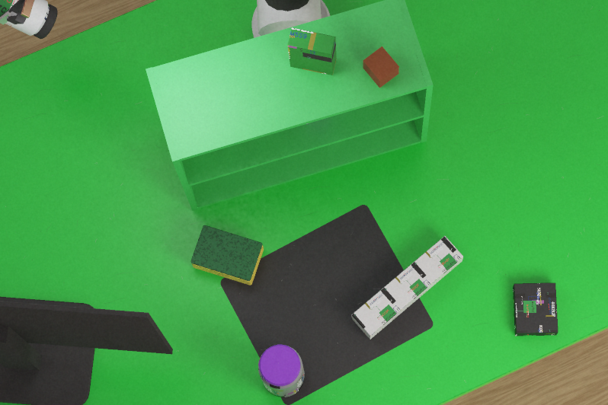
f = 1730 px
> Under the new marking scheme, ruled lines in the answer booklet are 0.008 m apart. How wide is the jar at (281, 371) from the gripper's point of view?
about 0.07 m
